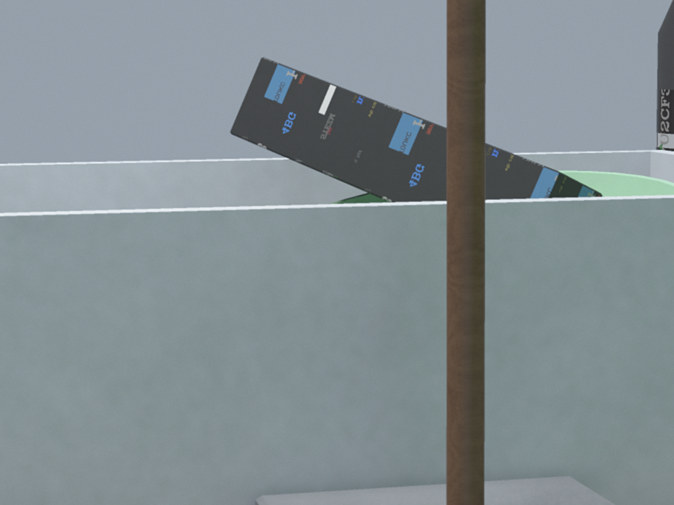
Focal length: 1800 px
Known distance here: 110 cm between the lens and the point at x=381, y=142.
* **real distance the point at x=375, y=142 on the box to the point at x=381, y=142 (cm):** 0.5
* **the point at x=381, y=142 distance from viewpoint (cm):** 110
